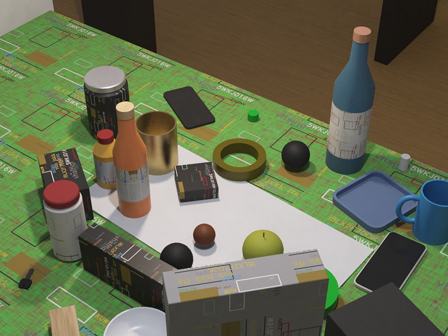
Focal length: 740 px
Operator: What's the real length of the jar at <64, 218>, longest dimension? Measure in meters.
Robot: 0.15m.
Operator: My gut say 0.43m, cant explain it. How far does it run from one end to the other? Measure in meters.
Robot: 0.15m.
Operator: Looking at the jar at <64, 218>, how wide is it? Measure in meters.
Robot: 0.06m.
